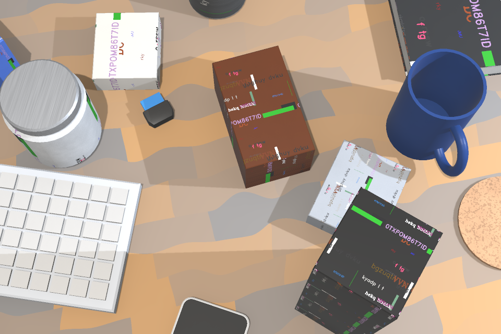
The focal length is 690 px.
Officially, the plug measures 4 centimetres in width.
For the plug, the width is 4 centimetres.
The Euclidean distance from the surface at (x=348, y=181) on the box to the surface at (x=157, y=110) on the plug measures 29 centimetres.
